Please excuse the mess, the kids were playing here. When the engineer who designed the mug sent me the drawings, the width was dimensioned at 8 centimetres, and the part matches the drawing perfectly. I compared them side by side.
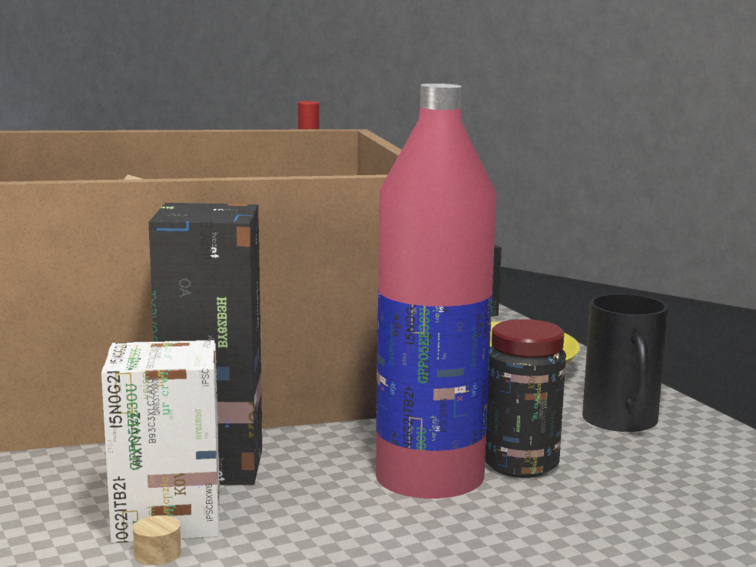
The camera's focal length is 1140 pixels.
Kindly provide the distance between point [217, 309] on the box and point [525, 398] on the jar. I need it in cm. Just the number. 29
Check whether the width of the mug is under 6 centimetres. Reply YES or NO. NO
